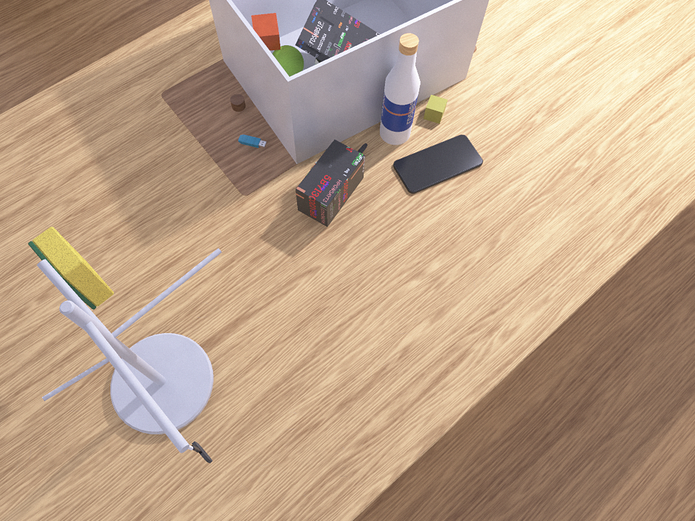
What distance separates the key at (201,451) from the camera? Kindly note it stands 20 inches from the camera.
20 inches.
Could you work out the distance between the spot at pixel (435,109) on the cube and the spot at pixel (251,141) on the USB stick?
11.8 inches.
